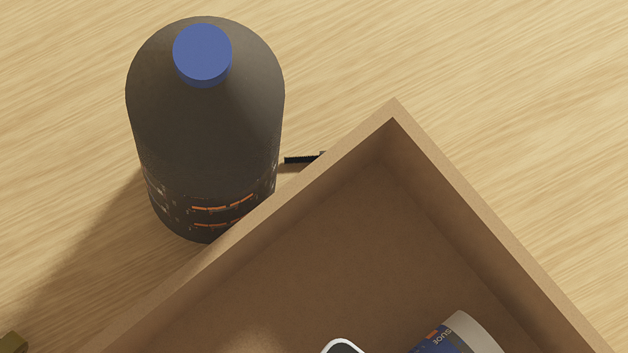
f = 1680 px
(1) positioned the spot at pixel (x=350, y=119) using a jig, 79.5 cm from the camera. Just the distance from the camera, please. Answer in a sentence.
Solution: The camera depth at the spot at pixel (x=350, y=119) is 79.5 cm.
